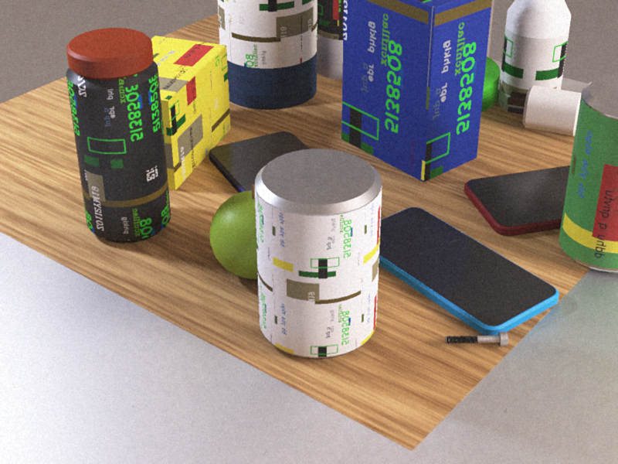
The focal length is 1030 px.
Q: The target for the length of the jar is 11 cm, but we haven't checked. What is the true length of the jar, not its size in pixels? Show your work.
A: Distance ~ 71.1 cm
Opposite edges: (107, 28), (131, 242)
Size in the image = sqrt((131 - 107)**2 + (242 - 28)**2) = 215 px
Physical size = distance * size in the image / focal length = 71.1 * 215 / 1030 = 14.8 cm
